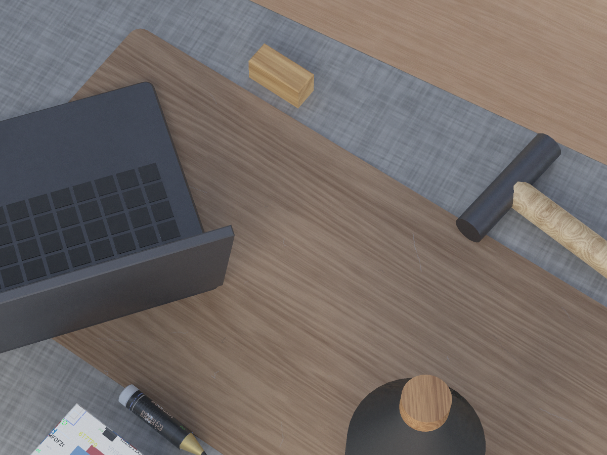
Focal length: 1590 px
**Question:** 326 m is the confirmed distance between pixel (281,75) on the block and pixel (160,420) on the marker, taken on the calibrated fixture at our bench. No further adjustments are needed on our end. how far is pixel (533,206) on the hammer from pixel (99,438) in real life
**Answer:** Looks like 457 mm.

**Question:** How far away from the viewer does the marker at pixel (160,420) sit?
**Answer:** About 1235 mm.

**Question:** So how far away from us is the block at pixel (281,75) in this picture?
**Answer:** The block at pixel (281,75) sits about 1369 mm away.

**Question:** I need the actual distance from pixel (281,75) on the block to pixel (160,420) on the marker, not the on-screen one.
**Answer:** That 326 m doesn't fit this picture. I'd estimate 326 mm.

